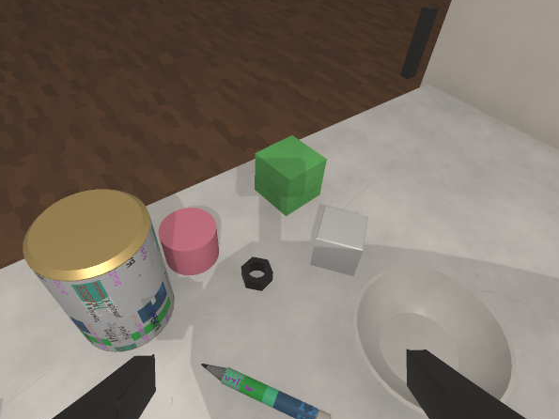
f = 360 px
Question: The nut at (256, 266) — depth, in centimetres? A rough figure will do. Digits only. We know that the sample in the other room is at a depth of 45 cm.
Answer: 33

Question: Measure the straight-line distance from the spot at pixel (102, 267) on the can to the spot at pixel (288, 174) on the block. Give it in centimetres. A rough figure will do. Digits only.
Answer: 20

